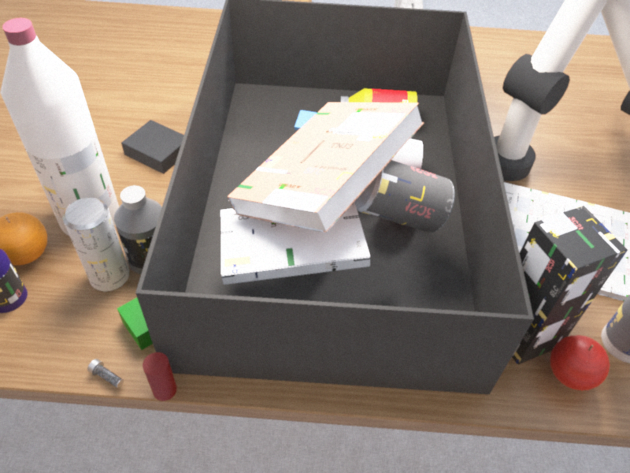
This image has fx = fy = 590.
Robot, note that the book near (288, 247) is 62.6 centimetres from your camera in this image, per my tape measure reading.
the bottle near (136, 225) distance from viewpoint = 66.6 centimetres
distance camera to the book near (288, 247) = 62.6 centimetres
